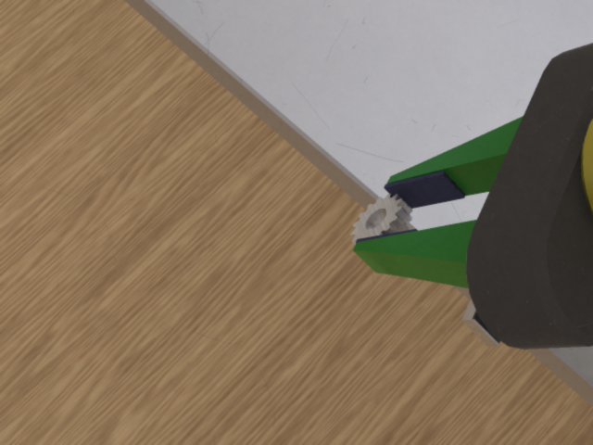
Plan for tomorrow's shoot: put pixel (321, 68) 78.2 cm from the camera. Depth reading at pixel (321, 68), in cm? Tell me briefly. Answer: Somewhere near 59.4 cm.
